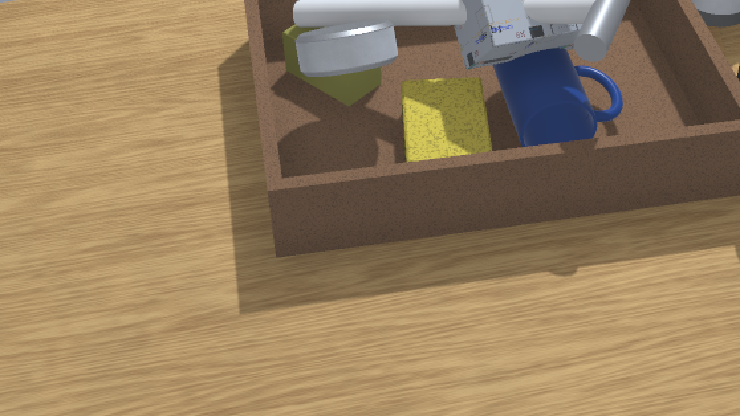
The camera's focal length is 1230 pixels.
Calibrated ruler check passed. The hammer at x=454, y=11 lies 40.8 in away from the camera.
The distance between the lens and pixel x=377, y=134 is 42.9 in.
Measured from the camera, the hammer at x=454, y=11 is 40.8 in away.
